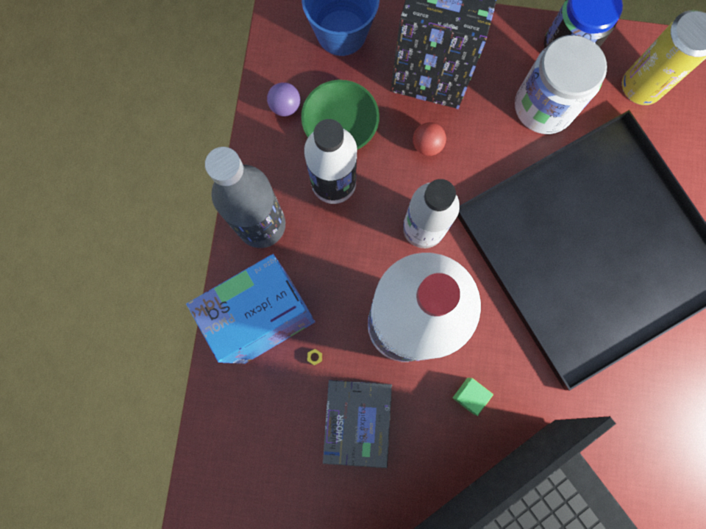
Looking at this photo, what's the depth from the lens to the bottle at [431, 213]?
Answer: 0.647 m
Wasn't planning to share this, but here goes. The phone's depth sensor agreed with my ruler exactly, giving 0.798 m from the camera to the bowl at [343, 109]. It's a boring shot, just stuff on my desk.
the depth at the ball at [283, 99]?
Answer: 0.764 m
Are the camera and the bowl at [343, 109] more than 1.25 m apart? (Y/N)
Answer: N
